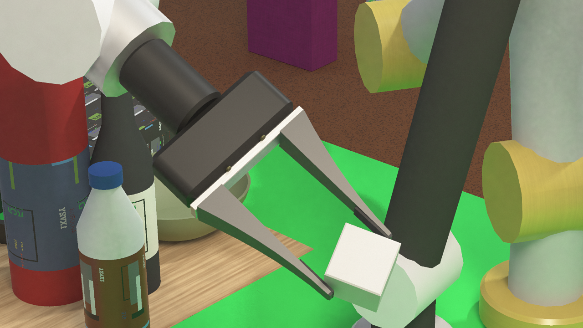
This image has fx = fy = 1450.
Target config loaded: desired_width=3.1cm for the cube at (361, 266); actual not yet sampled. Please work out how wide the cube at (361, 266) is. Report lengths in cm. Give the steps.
Depth ≈ 99.0 cm
Endpoints: (332, 256), (389, 278)
Apparent span = √((389 − 332)² + (278 − 256)²) = 61 px
Actual span = depth × apparent span ÷ focal length = 99.0 × 61 ÷ 1450 = 4.2 cm
